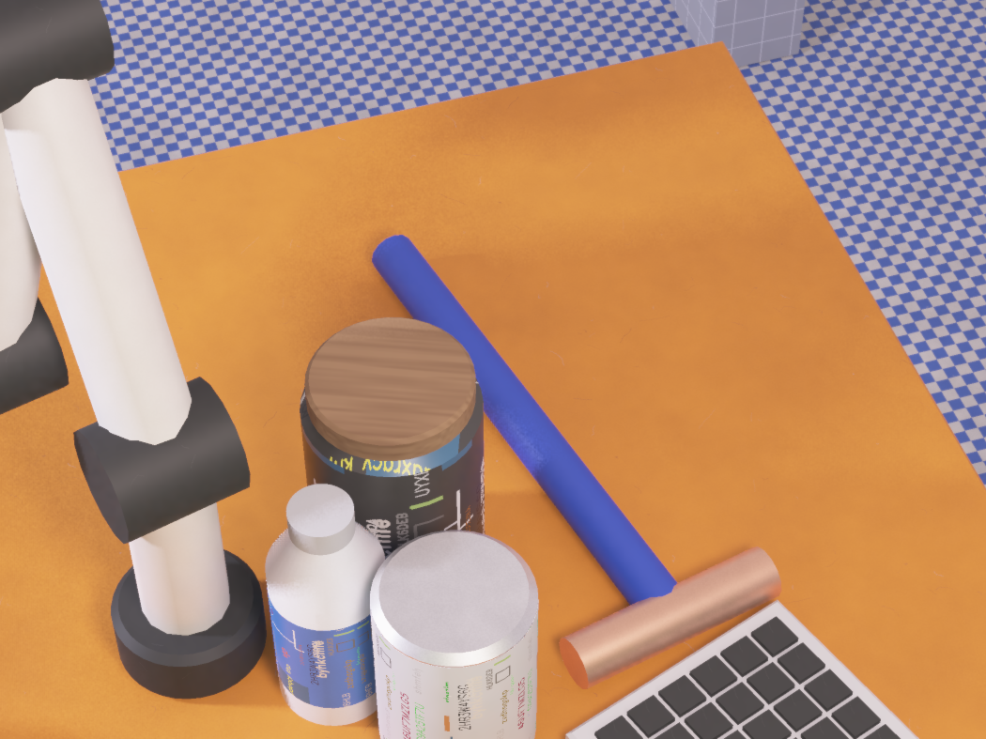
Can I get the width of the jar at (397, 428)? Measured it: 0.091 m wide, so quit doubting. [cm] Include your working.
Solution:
Physical span ≈ 9.1 cm (as stated)
There's nothing to calculate: the width is 9.1 cm.
